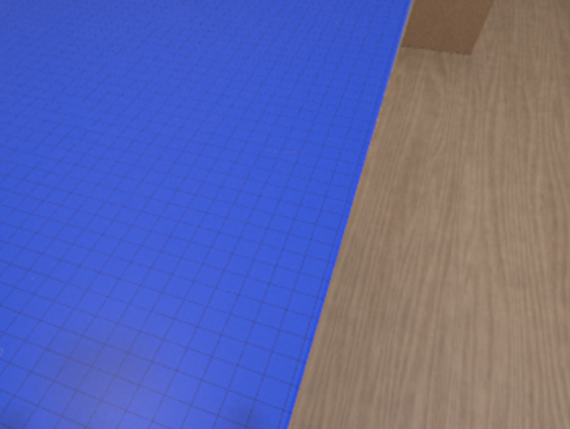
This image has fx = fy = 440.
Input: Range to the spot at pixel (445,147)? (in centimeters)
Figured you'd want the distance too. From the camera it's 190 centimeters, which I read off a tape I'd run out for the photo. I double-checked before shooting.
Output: 190 centimetres
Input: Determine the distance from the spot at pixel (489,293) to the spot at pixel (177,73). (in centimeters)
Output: 121.1 centimetres
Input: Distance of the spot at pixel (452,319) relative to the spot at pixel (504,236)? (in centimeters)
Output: 40.2 centimetres
